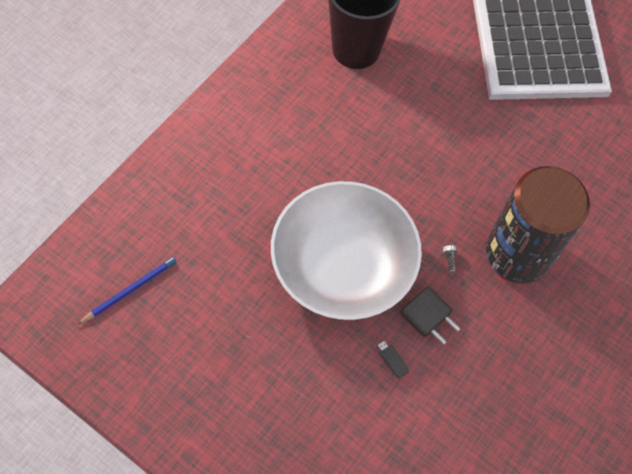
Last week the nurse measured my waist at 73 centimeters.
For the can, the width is 6.3 centimeters.
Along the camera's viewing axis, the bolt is 87.6 centimeters out.
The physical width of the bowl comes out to 13.9 centimeters.
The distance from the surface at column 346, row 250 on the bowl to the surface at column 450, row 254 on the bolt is 10.1 centimeters.
